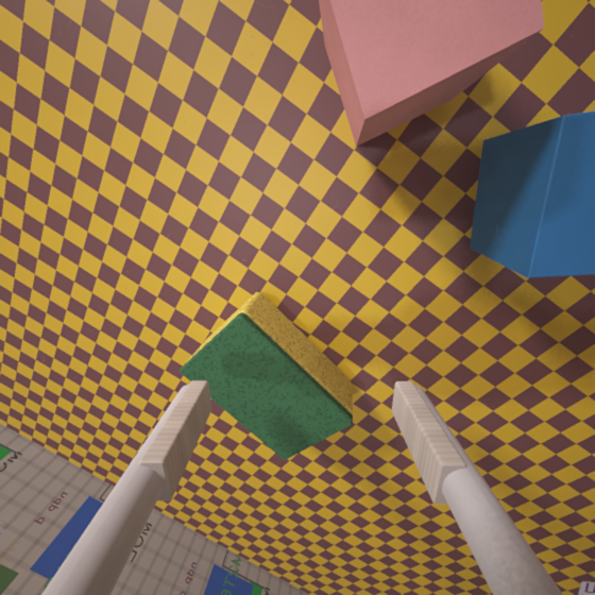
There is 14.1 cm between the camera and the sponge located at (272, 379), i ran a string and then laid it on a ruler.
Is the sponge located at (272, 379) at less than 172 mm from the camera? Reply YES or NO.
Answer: YES.
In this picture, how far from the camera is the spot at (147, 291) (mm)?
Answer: The depth is 174 mm.
